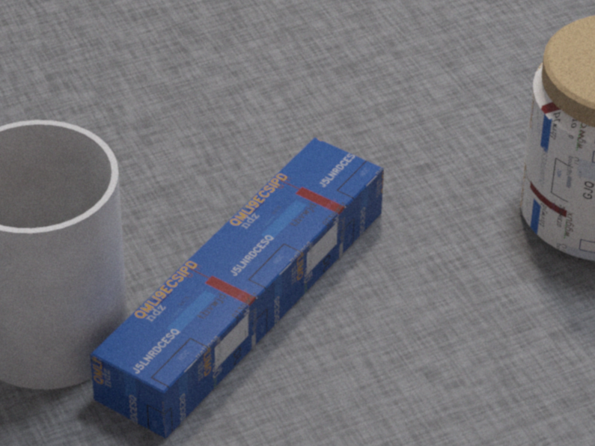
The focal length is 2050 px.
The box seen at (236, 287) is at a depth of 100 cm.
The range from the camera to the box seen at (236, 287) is 100 cm.
